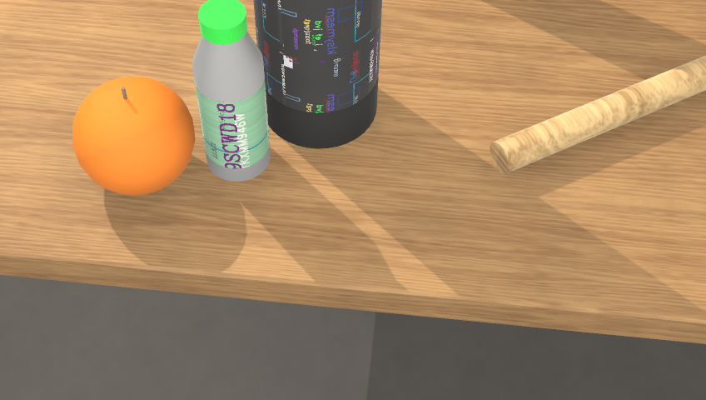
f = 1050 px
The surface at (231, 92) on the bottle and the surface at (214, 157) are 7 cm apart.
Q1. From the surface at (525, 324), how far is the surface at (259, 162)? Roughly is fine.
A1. around 21 cm

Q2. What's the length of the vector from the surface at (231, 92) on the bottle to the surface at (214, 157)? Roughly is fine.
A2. 7 cm

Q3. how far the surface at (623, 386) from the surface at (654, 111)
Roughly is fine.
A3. around 69 cm

